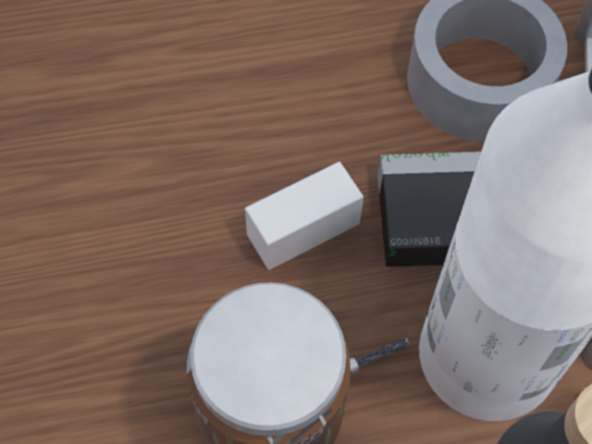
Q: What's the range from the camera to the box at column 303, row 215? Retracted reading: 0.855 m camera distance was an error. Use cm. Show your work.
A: True span ≈ 7.7 cm
Opposite edges: (252, 241), (357, 187)
Apparent span = √((357 − 252)² + (241 − 187)²) = 118 px
Focal length ≈ 1030 px
Depth = focal length × true span / apparent span = 1030 × 7.7 / 118 = 67.2 cm
